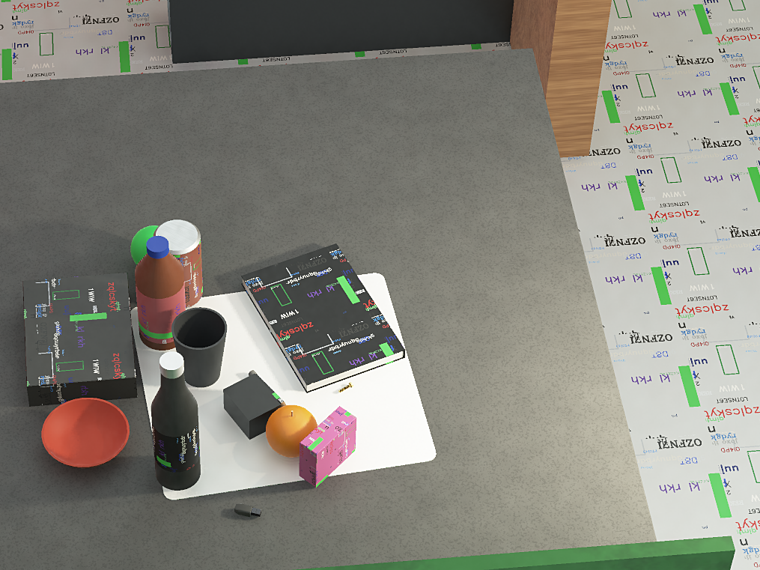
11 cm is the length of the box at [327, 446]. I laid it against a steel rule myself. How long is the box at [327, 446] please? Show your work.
Real span ≈ 11.0 cm (your figure)
So the length is 11.0 cm.
